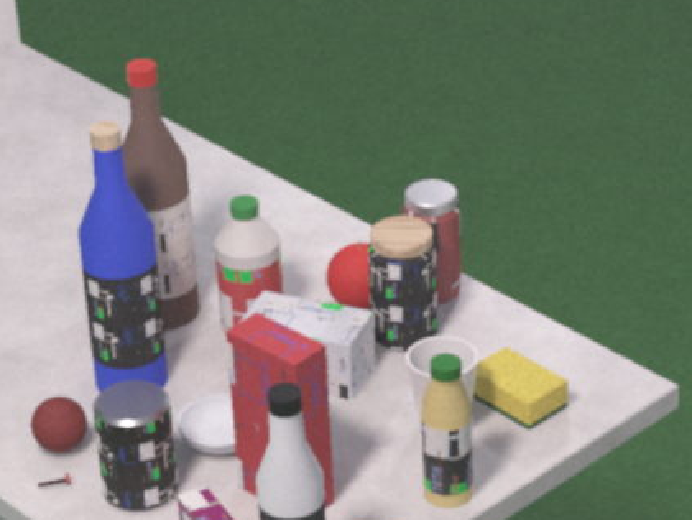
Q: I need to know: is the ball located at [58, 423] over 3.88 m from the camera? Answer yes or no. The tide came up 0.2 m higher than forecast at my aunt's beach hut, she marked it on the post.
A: no
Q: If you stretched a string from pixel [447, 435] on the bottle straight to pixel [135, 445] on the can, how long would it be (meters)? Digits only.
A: 0.3
